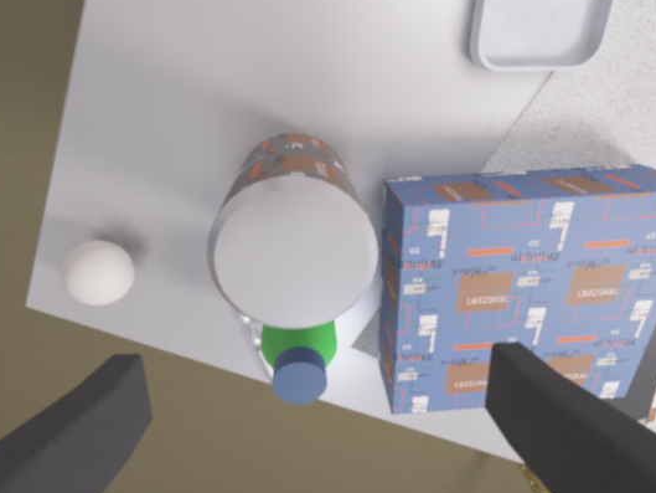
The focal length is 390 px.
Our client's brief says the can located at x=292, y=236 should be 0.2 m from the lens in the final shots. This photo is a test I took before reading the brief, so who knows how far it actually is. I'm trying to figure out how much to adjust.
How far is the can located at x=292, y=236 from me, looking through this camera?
It's roughly 0.161 m from the lens.
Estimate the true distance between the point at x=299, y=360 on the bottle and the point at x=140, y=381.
It comes to 0.104 m.
